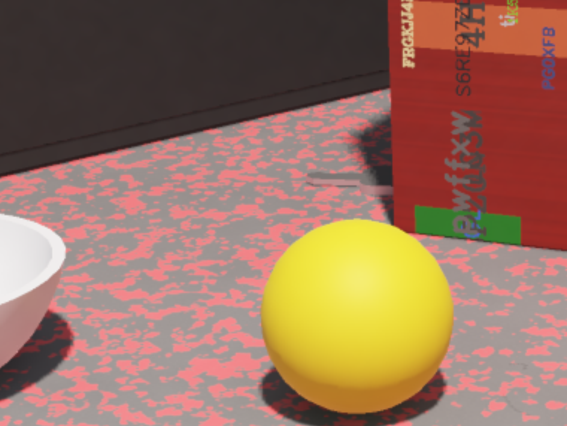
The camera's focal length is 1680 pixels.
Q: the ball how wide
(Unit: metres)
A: The ball: about 0.041 metres.
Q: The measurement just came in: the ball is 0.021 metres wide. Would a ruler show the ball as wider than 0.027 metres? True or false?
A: False.
